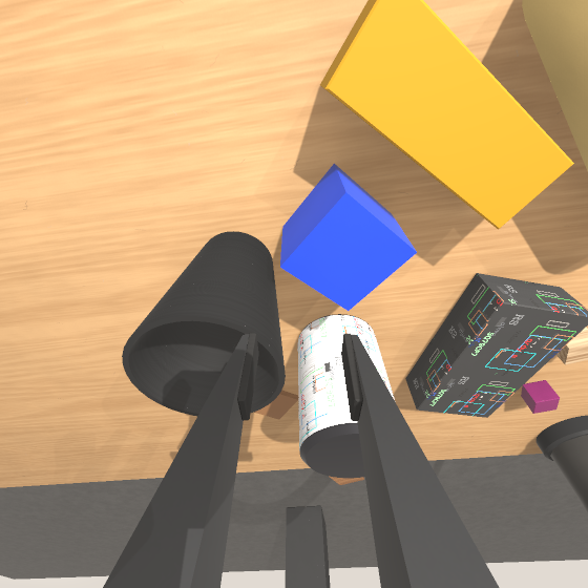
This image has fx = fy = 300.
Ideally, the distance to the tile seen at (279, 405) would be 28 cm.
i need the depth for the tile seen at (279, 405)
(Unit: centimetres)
34.8 cm
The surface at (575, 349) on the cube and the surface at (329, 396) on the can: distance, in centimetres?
23.3 cm
